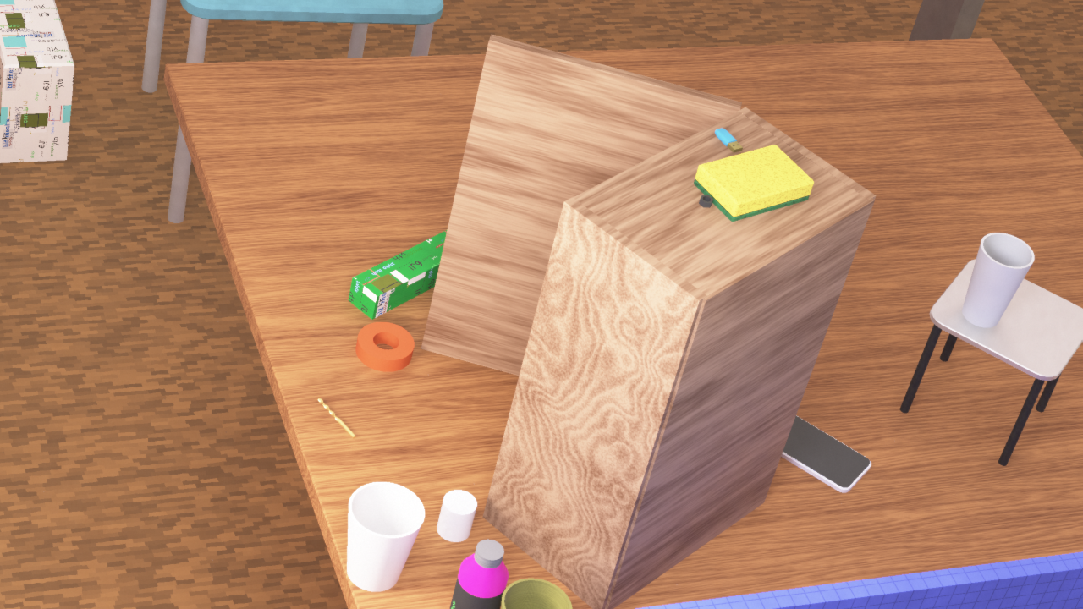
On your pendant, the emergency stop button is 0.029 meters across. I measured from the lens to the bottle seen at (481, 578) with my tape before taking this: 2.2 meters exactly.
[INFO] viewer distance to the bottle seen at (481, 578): 2.2 meters.
